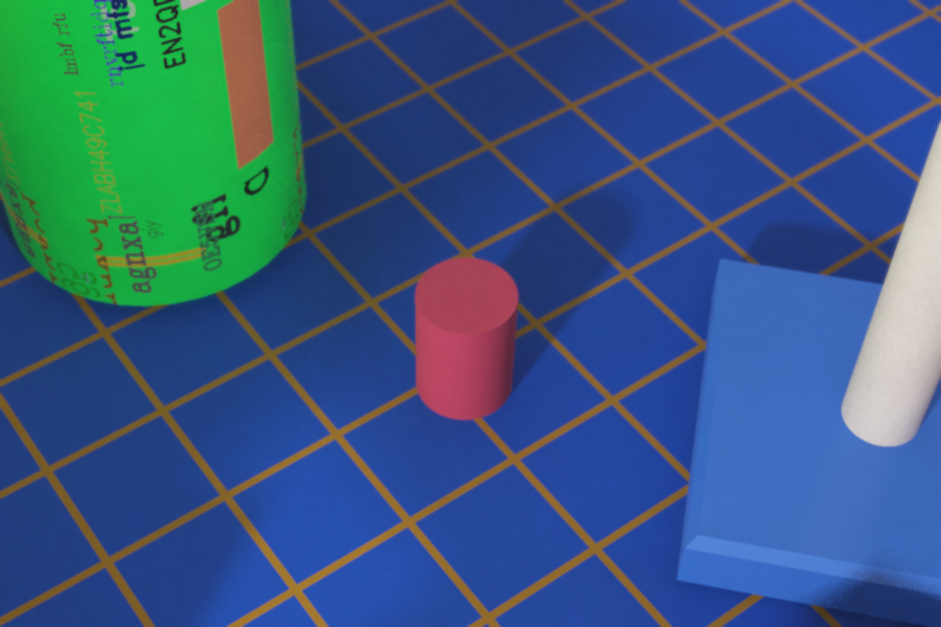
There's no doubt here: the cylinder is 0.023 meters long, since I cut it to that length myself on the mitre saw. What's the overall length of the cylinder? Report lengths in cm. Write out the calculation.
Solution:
Actual span = 2.3 cm (from the question)
Answer: 2.3 cm
